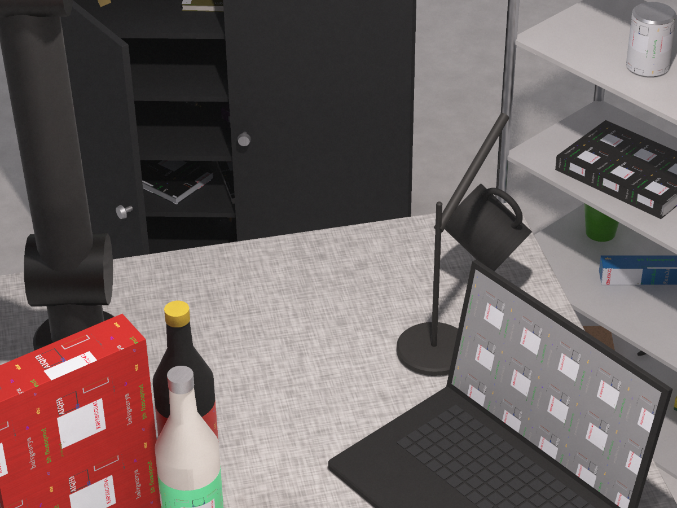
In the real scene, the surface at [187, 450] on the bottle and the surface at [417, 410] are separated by 0.4 m, point to point.
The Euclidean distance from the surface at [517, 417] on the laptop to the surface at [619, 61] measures 0.9 m.
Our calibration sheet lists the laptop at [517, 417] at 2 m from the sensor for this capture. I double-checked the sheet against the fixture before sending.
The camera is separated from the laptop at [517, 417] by 2 m.
